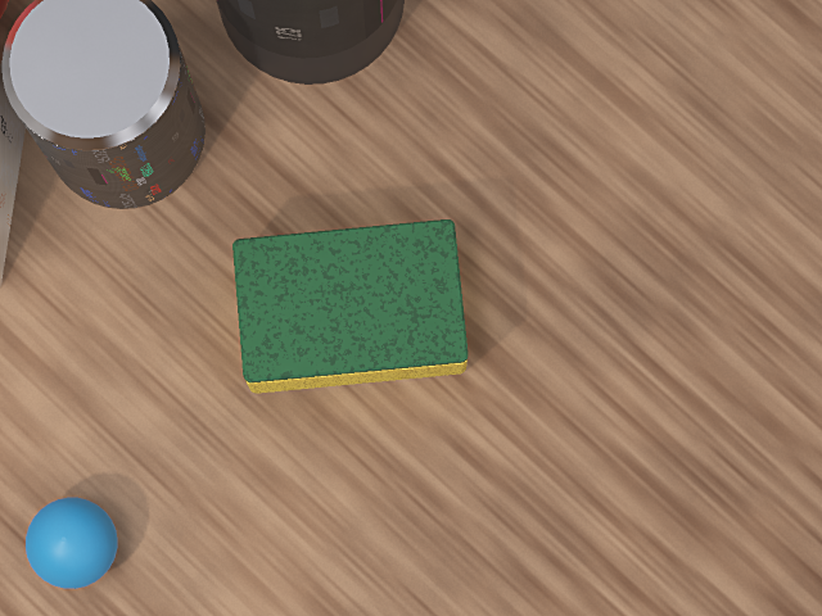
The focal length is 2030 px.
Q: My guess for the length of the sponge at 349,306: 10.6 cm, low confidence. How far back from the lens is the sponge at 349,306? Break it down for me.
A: Physical size ≈ 9.8 cm
Edges: (238, 316), (461, 295)
Size in the image = √((461 − 238)² + (316 − 295)²) = 224 px
Depth = focal length × physical size / size in the image = 2030 × 9.8 / 224 = 88.8 cm
